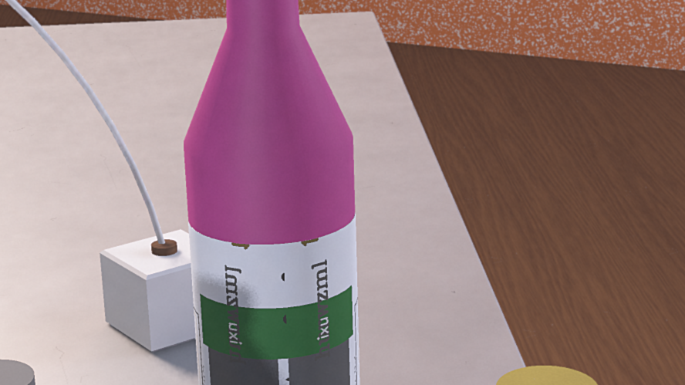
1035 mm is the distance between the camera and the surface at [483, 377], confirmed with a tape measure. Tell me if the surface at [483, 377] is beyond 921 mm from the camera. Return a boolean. True
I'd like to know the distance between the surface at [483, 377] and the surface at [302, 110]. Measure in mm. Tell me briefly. It comes to 321 mm.
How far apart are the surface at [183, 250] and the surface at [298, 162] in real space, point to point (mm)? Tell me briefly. 348 mm
